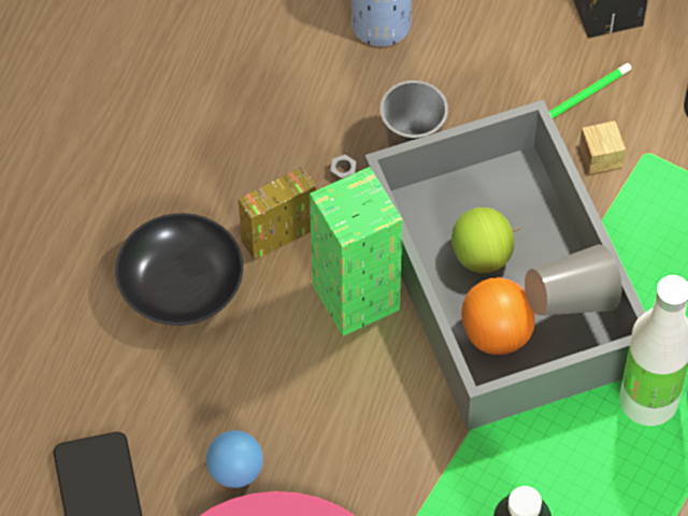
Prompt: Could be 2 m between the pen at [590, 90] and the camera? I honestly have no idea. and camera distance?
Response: 2.8 m.

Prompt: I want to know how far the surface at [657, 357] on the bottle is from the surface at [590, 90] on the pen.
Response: 0.4 m.

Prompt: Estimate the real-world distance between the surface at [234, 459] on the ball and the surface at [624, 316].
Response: 0.4 m.

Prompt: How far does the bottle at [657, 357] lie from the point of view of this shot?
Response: 2.4 m.

